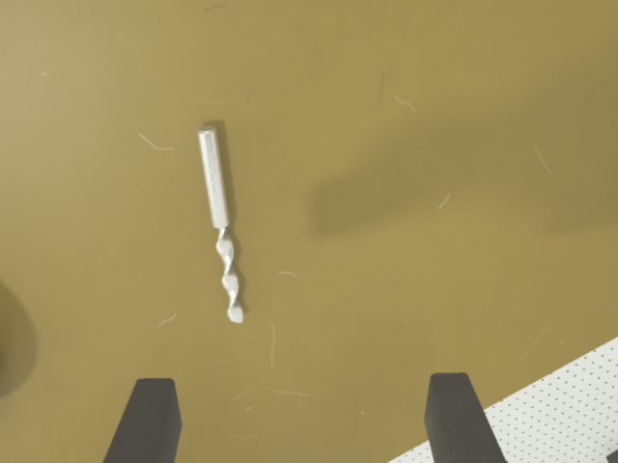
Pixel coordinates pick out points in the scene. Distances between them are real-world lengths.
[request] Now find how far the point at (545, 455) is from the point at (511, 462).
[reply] 9.6 centimeters
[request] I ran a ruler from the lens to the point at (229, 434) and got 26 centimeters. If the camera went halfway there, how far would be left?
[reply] 13 centimeters
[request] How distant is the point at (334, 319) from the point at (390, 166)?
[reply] 6.8 centimeters
